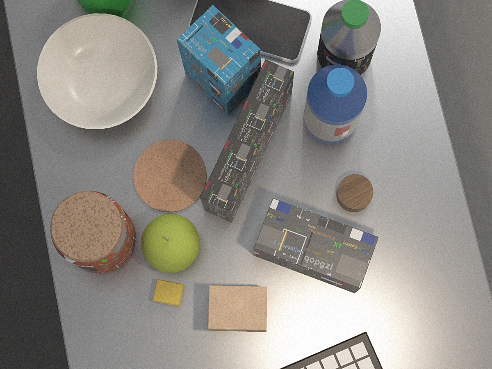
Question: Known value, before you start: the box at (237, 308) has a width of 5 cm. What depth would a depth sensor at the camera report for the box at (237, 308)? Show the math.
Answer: Actual span ≈ 5.0 cm (given)
Edges: (208, 308), (266, 309)
Span in pixels = √((266 − 208)² + (309 − 308)²) = 58 px
Focal length ≈ 970 px
Depth = focal length × actual span ÷ span in pixels = 970 × 5.0 ÷ 58 = 83.6 cm
